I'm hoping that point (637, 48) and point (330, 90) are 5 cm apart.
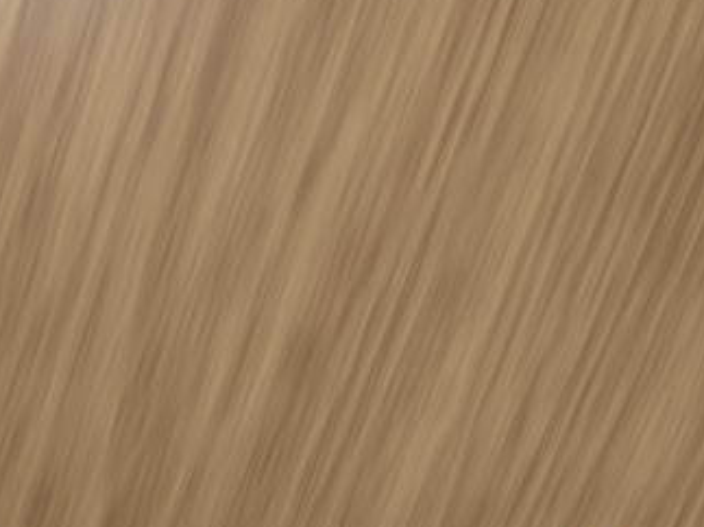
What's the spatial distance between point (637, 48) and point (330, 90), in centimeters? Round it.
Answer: Around 7 cm, point to point.
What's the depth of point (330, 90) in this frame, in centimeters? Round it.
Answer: 12 cm or so.
